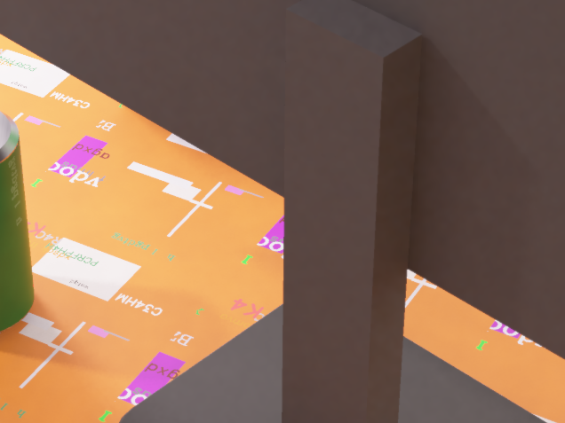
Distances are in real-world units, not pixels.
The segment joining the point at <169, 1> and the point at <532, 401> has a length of 30.1 centimetres.
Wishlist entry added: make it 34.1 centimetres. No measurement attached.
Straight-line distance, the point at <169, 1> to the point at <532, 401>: 30.1 centimetres.
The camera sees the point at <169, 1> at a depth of 89.8 centimetres.
